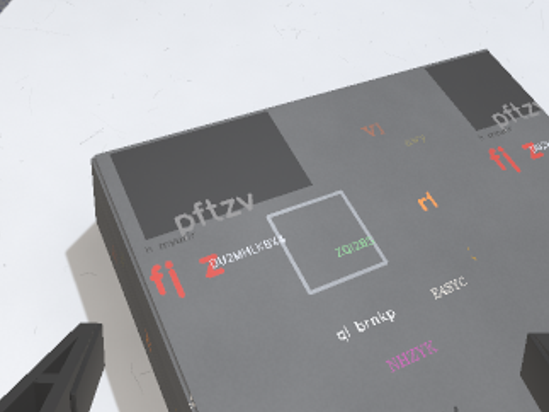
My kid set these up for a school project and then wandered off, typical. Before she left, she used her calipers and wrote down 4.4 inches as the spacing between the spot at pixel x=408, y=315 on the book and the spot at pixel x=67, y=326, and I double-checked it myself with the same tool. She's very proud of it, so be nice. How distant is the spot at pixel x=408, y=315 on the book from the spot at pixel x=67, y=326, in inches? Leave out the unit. 4.4
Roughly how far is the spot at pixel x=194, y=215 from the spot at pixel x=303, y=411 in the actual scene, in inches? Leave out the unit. 2.6
